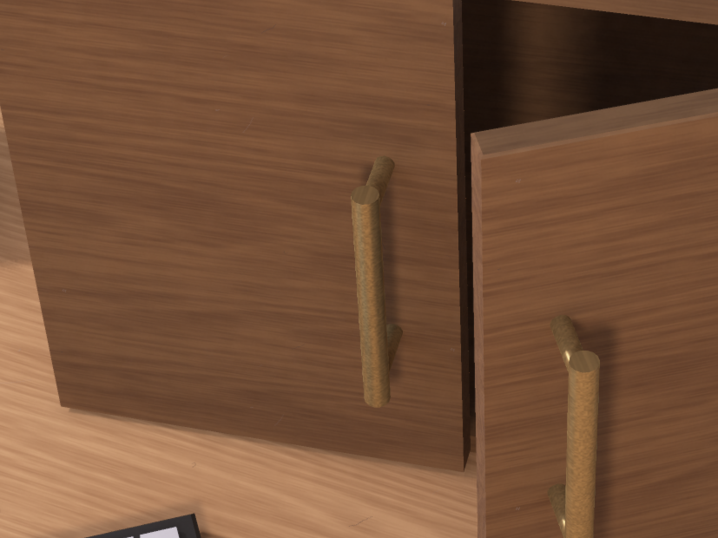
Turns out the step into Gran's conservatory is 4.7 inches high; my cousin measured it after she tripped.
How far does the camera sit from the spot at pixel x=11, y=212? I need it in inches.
46.2
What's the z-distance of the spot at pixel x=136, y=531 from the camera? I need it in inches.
39.4
